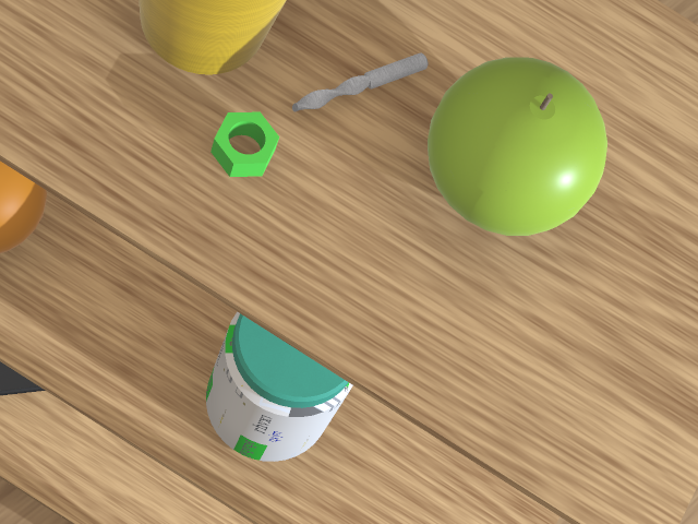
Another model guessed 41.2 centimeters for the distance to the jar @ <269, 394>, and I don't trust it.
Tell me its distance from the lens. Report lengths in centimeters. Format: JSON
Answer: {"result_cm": 82.8}
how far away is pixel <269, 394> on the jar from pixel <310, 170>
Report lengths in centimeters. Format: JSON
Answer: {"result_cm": 16.9}
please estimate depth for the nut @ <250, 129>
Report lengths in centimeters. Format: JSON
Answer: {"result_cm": 69.8}
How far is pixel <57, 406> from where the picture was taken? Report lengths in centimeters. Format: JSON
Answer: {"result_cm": 119.8}
